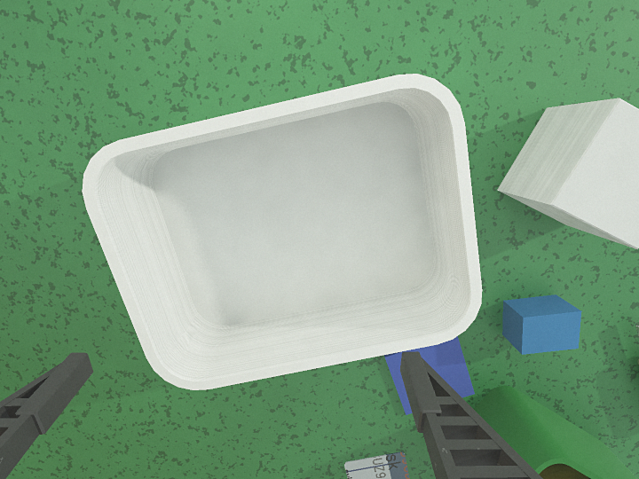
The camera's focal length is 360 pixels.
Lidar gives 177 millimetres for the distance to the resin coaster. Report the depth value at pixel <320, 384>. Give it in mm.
293 millimetres
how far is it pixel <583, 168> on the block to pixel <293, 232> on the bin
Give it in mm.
174 millimetres
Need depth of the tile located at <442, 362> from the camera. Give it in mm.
285 millimetres
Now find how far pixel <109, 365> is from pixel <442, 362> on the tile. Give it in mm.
266 millimetres
